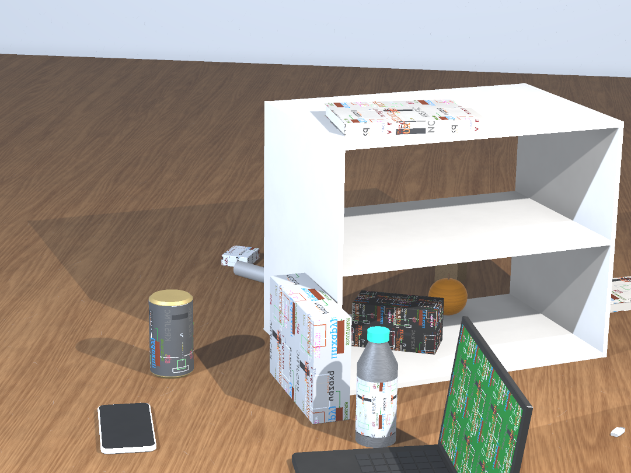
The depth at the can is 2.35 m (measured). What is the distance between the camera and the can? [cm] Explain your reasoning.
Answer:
Depth = 235.0 cm (given)
No estimate is needed, so the answer is 235.0 cm.
